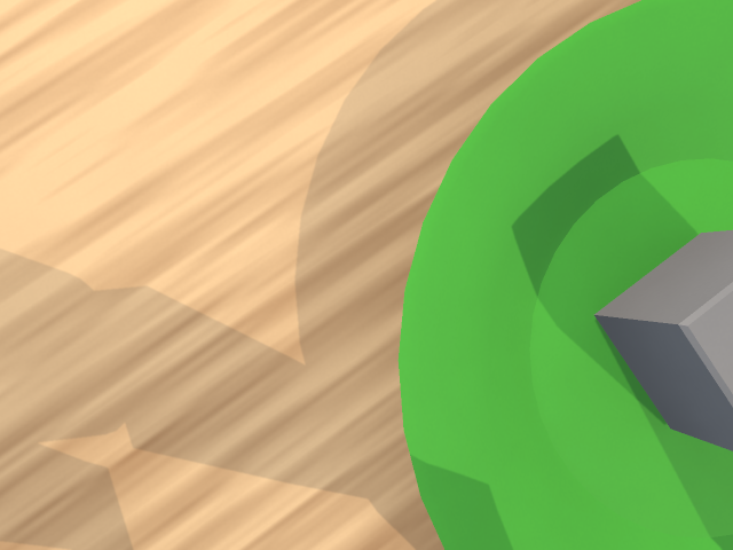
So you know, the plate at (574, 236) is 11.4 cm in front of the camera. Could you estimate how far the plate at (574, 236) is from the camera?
The plate at (574, 236) sits 11.4 cm from the camera.

